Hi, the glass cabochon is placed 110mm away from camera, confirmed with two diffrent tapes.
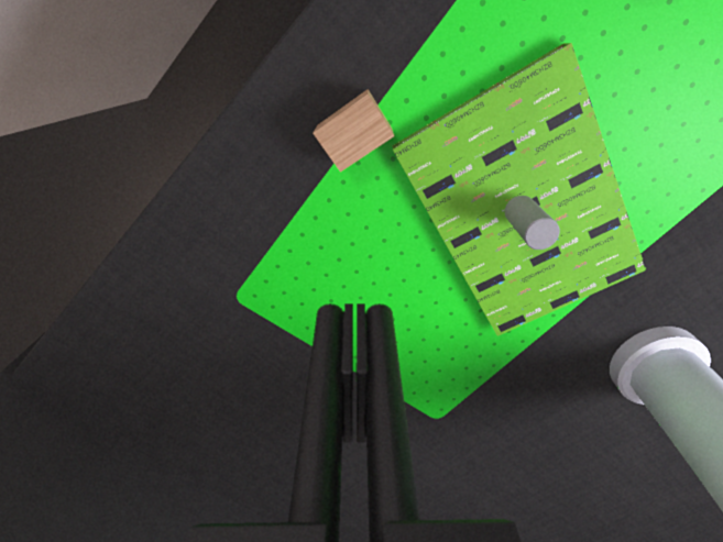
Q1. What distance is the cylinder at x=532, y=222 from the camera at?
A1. About 305mm.

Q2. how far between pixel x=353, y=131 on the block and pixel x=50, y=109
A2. Estimated: 748mm.

